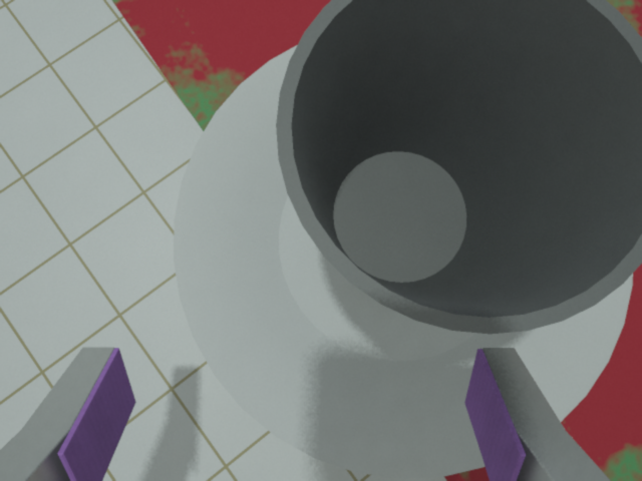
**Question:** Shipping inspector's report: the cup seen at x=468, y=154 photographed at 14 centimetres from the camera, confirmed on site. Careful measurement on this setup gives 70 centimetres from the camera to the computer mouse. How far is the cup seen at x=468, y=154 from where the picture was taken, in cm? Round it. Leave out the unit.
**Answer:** 14

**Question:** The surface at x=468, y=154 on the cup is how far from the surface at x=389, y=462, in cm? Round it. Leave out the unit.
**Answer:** 9

